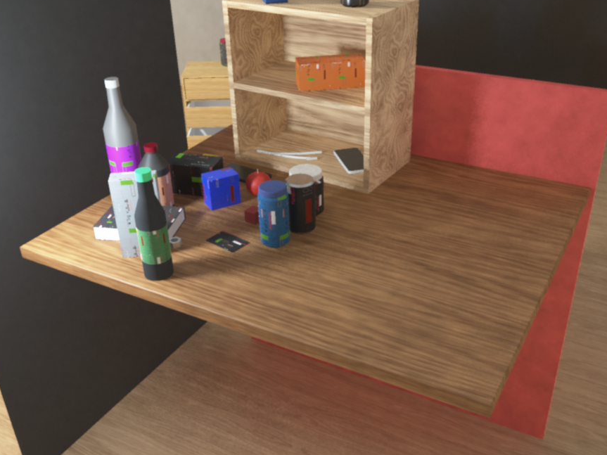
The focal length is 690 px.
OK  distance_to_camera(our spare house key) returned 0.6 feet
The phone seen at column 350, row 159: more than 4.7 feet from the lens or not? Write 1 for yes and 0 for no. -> 1
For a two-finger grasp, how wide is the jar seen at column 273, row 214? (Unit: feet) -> 0.2 feet
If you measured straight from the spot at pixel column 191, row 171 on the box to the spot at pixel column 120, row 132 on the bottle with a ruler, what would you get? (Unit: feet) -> 0.6 feet
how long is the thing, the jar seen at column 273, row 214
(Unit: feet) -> 0.5 feet
